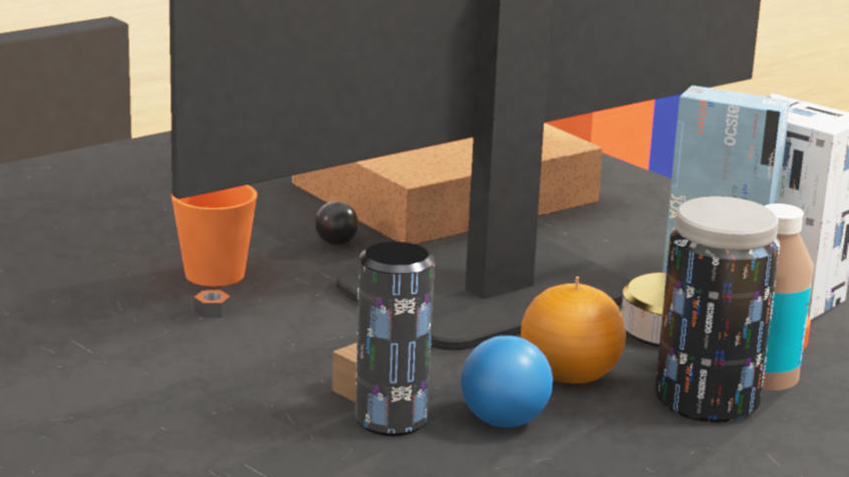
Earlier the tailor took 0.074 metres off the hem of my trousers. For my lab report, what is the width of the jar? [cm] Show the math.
Depth ≈ 129.0 cm
Edge pixels: (663, 304), (771, 315)
Span in pixels = √((771 - 663)² + (315 - 304)²) = 109 px
Focal length ≈ 1760 px
Physical span = depth × span in pixels / focal length = 129.0 × 109 / 1760 = 8.0 cm
